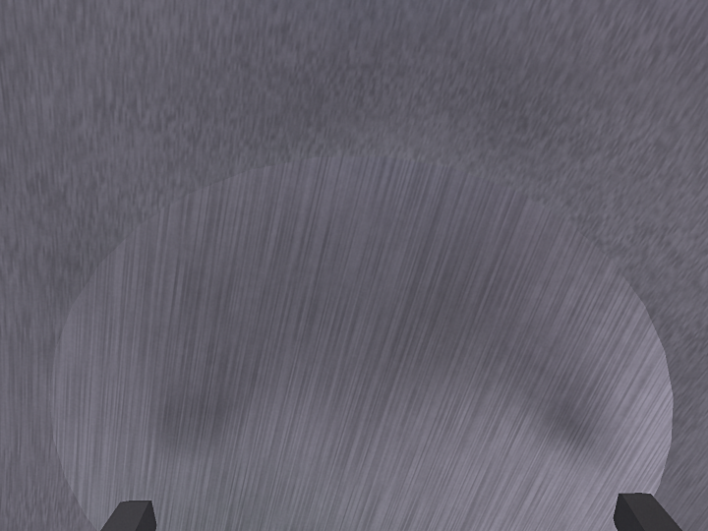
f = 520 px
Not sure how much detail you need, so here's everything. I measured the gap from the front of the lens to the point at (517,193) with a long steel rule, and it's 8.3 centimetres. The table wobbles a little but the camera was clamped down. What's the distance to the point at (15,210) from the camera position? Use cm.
approximately 8.2 centimetres
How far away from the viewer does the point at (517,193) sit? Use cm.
8.3 centimetres
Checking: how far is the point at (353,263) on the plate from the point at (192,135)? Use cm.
approximately 3.3 centimetres
